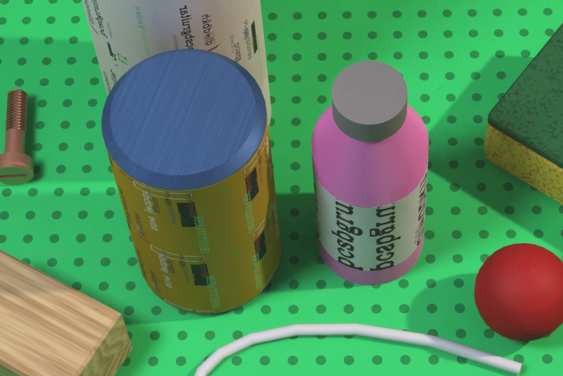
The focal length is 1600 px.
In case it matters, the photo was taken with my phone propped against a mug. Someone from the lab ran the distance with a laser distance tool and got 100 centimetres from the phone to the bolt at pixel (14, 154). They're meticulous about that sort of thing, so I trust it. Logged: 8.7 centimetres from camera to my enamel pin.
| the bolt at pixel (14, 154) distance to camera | 100 centimetres |
